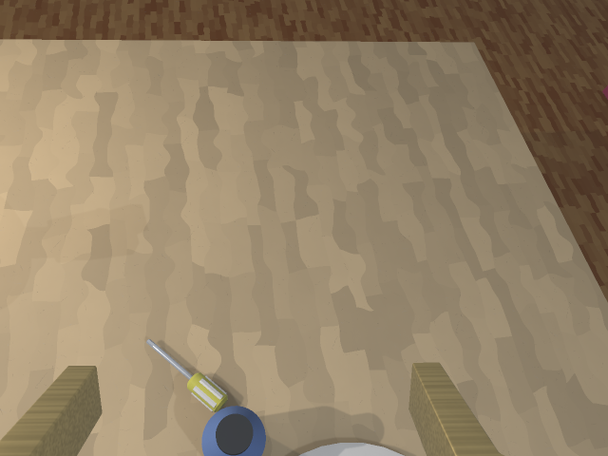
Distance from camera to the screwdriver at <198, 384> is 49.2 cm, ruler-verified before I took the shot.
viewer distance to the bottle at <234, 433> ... 37.4 cm
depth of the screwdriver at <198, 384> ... 49.2 cm
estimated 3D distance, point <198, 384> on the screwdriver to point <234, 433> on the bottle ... 13.1 cm
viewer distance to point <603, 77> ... 220.7 cm
